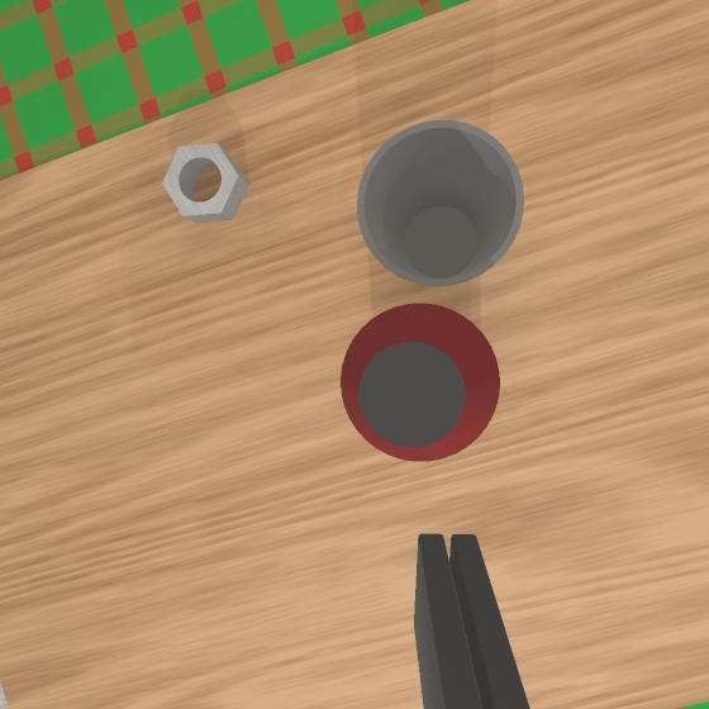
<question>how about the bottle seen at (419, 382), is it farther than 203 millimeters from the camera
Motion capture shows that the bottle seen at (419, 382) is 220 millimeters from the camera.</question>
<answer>Yep.</answer>
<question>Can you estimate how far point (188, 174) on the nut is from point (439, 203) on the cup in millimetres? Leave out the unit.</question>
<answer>179</answer>
